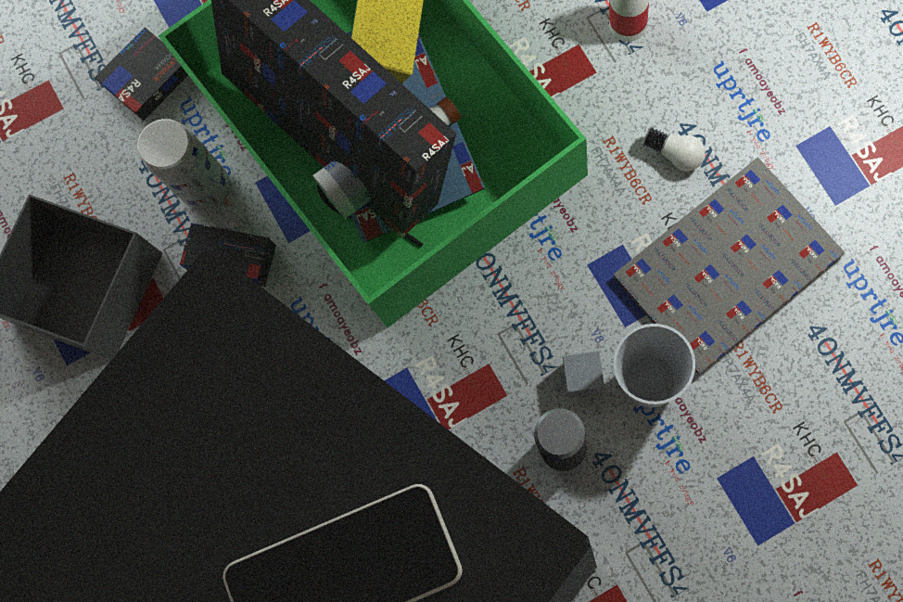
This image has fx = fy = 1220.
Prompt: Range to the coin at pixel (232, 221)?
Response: I'd say 1.45 meters.

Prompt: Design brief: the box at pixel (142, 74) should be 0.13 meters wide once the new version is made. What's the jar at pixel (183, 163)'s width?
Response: About 0.06 meters.

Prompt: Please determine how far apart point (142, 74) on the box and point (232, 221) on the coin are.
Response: Roughly 0.21 meters.

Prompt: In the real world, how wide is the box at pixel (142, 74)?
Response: It's about 0.08 meters across.

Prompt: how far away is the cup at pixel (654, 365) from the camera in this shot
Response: I'd say 1.41 meters.

